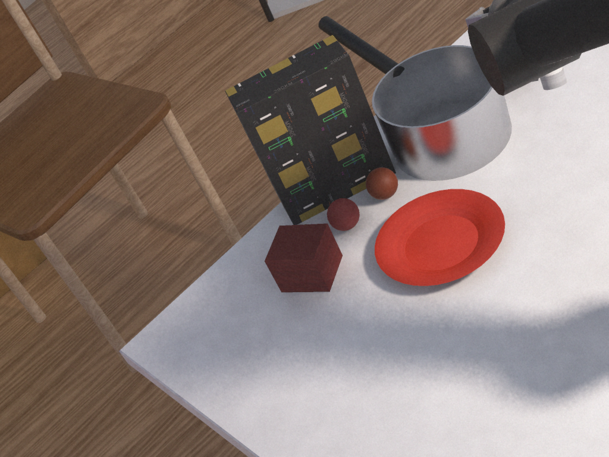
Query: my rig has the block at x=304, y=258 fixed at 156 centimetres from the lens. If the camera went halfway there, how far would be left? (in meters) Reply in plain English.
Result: That comes to 0.78 metres.
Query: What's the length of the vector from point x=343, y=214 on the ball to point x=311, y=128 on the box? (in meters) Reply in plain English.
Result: A string stretched from point x=343, y=214 on the ball to point x=311, y=128 on the box would measure 0.14 metres.
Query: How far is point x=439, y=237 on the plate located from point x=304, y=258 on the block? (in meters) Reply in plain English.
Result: Measured point to point, point x=439, y=237 on the plate and point x=304, y=258 on the block are 0.21 metres apart.
